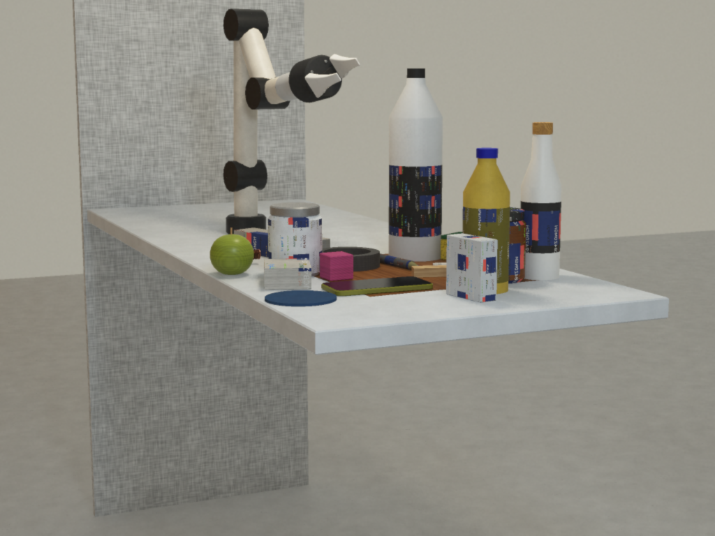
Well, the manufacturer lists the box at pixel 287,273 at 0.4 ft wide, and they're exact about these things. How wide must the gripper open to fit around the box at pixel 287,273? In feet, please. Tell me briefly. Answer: The span of the box at pixel 287,273 from edge to edge is 0.4 ft.
